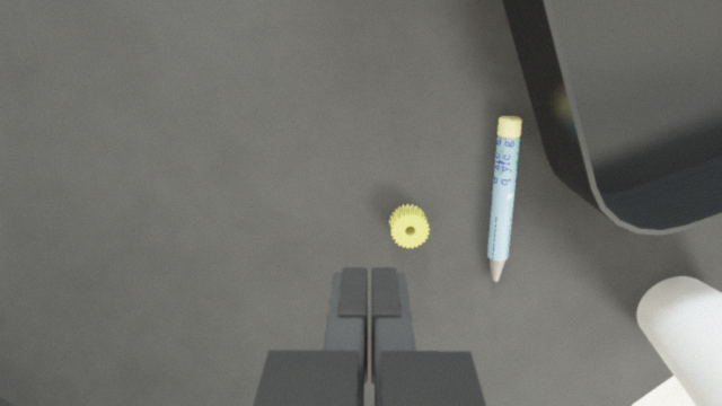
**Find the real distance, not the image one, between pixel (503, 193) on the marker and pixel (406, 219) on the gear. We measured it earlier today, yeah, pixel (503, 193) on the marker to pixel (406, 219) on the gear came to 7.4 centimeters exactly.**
7.4 centimeters

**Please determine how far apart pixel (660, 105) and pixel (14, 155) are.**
47.4 centimeters

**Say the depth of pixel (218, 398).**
44.1 centimeters

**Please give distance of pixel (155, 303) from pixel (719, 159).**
45.4 centimeters

